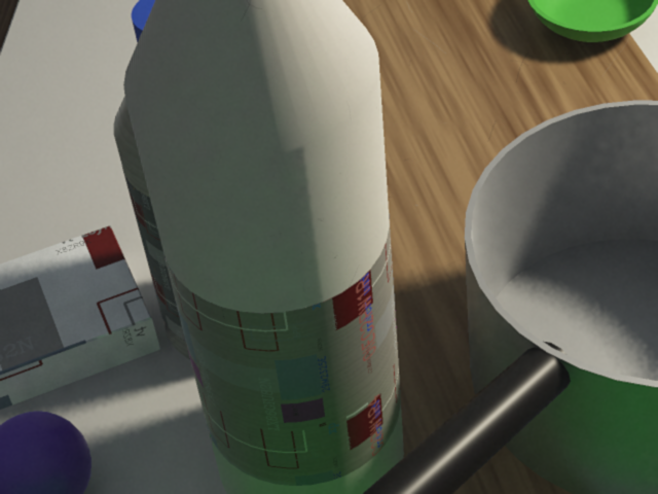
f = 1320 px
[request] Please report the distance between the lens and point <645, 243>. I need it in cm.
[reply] I'd estimate 69.1 cm.
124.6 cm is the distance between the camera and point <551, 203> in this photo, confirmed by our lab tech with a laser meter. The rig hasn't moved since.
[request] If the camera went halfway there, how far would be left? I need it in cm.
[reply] Going by the figure you gave, it's 62.3 cm.
